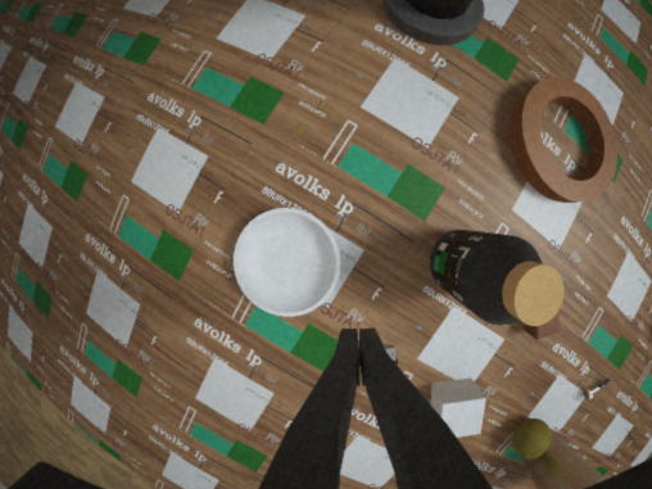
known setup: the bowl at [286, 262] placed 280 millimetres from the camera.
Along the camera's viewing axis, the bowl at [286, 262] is 280 millimetres out.
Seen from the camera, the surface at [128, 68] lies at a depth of 280 millimetres.
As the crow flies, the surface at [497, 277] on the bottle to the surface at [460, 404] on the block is 147 millimetres.
